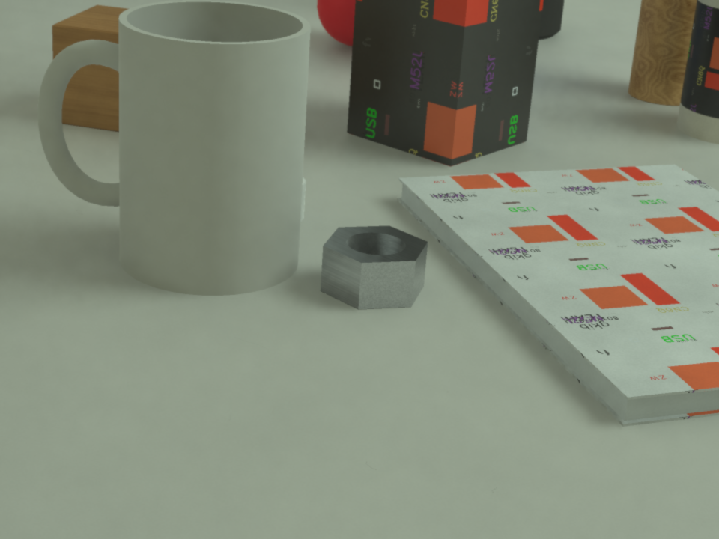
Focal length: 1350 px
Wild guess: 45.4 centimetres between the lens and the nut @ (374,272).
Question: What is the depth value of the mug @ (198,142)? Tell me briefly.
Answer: Around 51.7 centimetres.

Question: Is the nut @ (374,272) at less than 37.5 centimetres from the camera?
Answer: no

